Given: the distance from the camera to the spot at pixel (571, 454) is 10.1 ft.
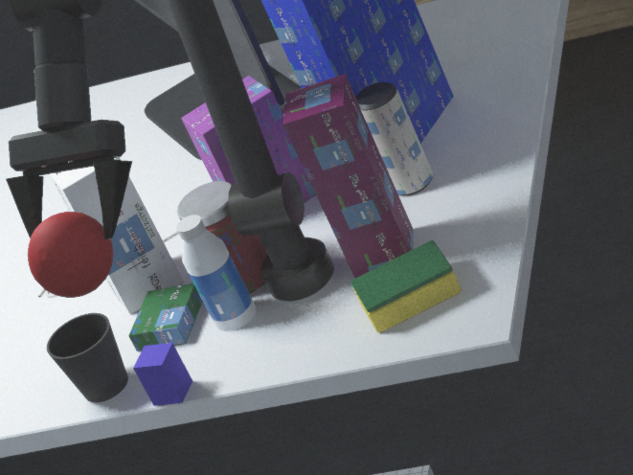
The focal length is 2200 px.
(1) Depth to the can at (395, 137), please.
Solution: 8.4 ft
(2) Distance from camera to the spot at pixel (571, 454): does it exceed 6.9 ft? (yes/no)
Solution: Yes
